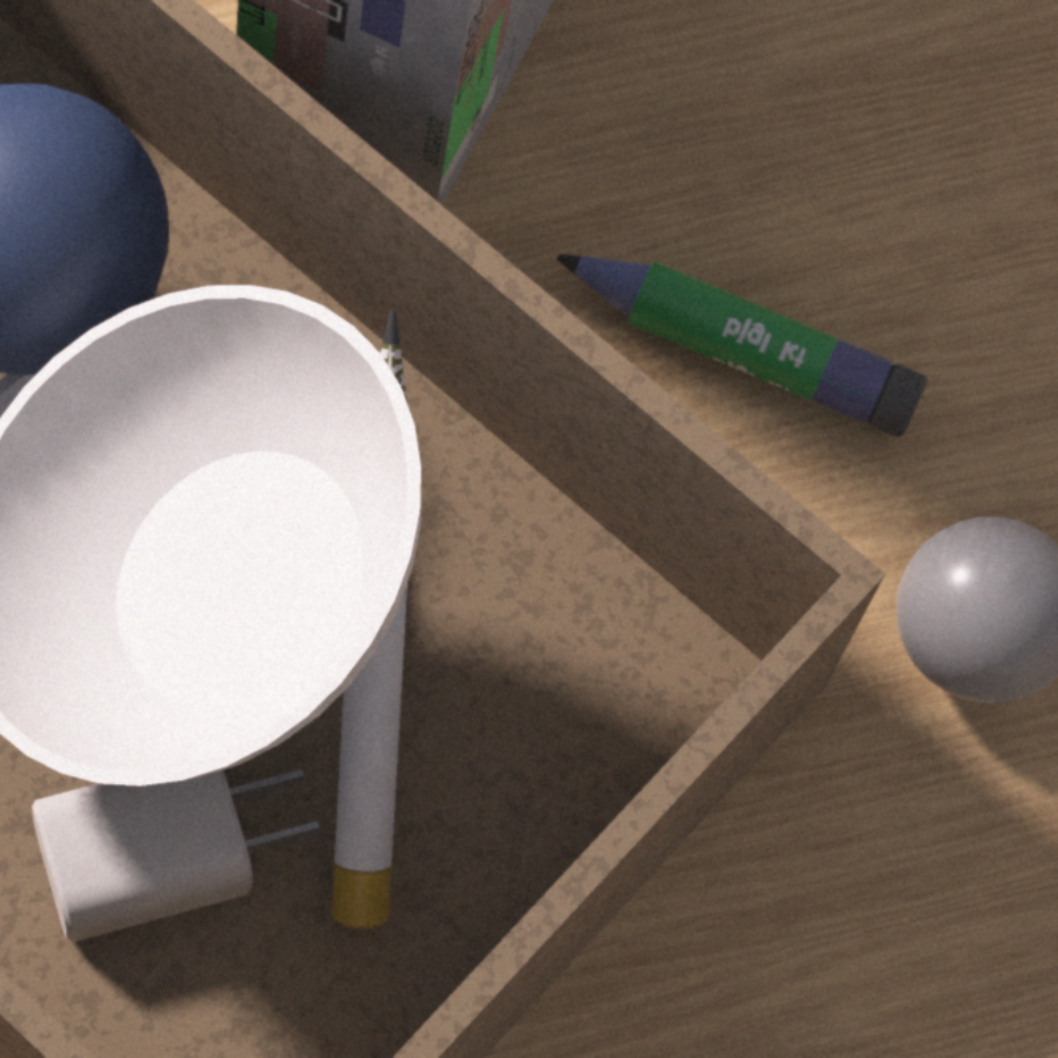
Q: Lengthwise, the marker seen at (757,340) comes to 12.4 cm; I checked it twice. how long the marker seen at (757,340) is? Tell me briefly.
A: 12.4 cm end to end.
